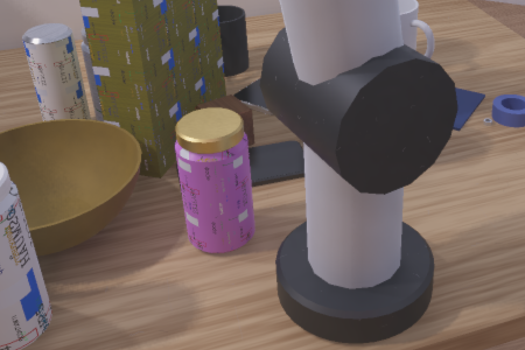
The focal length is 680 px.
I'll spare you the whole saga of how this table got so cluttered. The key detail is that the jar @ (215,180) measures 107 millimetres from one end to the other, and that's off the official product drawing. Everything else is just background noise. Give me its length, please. 107 millimetres
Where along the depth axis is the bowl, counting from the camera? 582 millimetres
